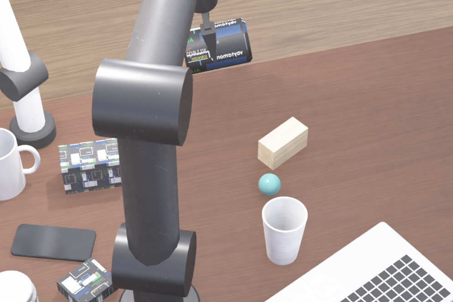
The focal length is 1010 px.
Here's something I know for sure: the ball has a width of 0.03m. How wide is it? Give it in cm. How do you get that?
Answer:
Real size ≈ 3.0 cm (from the question)
Answer: 3.0 cm
